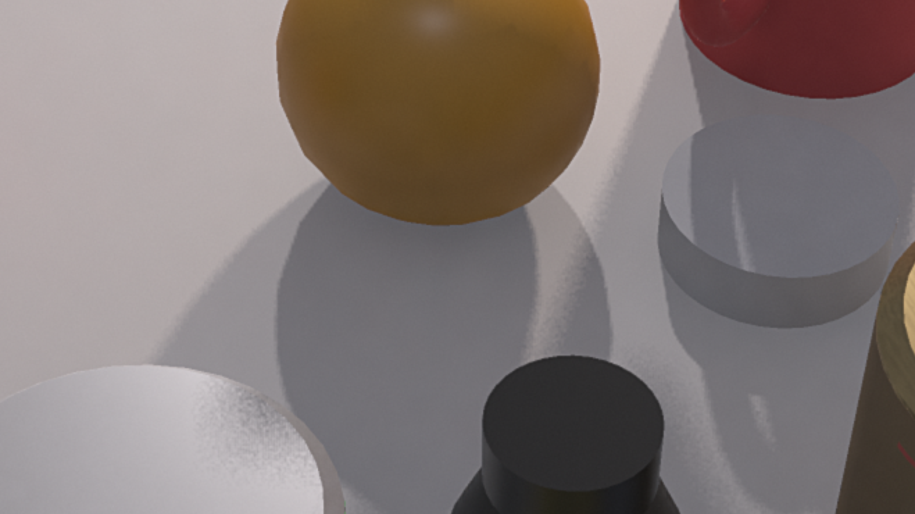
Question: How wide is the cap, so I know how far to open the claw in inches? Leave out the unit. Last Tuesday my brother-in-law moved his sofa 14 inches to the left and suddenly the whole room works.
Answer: 2.2

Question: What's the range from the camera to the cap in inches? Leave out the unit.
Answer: 20.2

